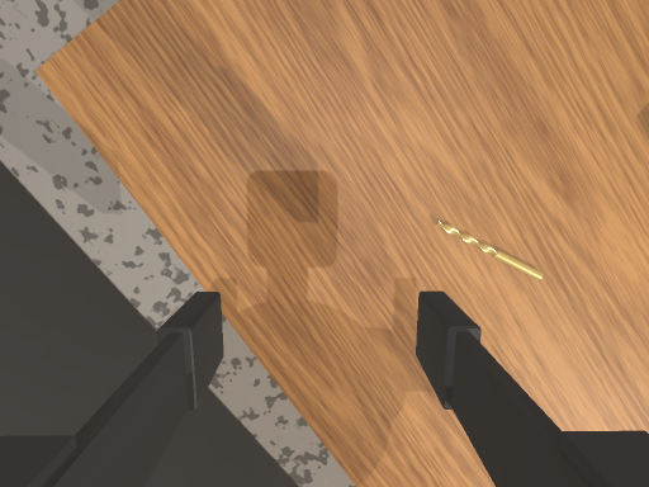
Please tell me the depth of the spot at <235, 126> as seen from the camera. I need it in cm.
Approximately 17.1 centimetres.
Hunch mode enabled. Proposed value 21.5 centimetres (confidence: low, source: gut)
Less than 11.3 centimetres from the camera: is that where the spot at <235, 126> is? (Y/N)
N.
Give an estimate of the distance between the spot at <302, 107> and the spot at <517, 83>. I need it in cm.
roughly 9.6 centimetres
